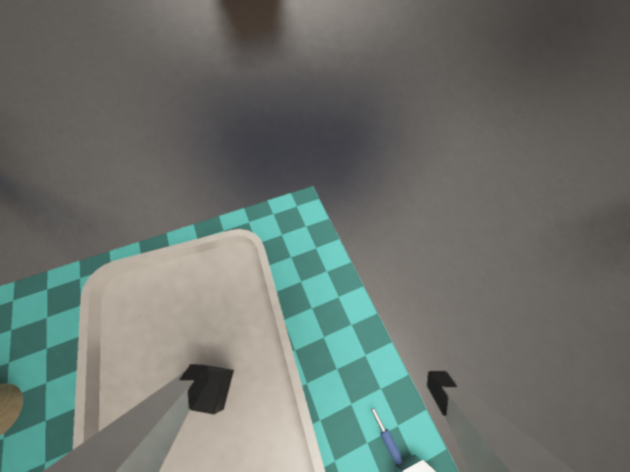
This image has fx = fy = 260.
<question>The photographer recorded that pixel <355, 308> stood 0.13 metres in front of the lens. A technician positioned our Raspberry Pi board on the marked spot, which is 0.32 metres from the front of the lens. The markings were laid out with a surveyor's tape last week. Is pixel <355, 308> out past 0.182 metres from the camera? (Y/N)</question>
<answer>N</answer>
